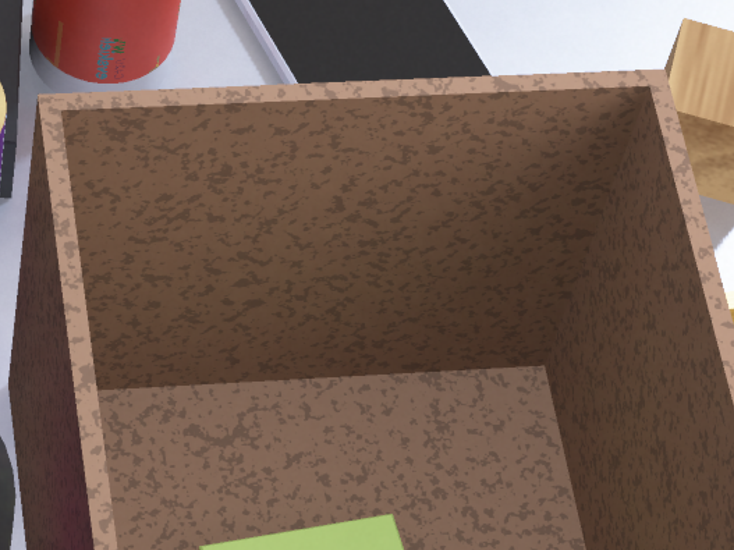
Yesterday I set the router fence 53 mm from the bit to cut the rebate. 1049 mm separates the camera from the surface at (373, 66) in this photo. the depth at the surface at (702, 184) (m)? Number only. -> 1.043
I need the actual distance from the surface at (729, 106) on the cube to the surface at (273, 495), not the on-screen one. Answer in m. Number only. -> 0.205
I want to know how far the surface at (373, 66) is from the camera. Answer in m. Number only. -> 1.049
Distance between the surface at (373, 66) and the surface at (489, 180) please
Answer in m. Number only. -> 0.158
